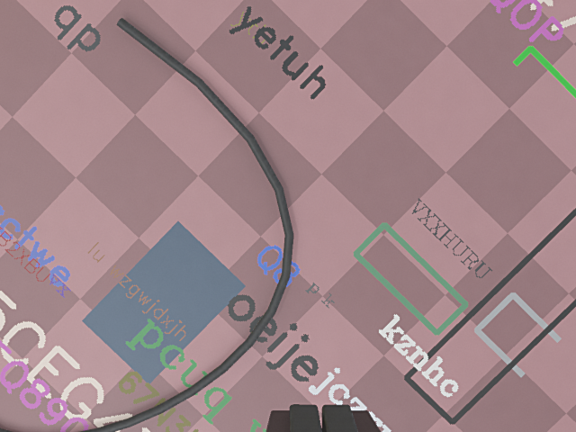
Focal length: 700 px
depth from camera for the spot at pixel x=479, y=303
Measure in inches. Close to 14.7 in.
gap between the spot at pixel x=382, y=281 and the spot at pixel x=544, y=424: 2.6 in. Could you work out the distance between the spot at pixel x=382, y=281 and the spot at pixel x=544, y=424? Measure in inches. You said it's 2.6 in.
